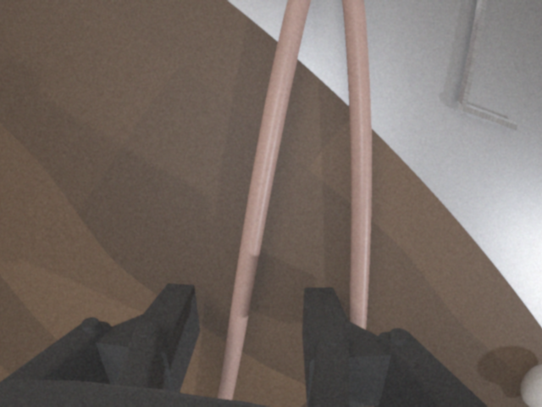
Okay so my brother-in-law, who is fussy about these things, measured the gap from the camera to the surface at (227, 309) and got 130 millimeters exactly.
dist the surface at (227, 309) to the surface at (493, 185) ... 110 millimeters
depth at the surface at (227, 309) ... 130 millimeters
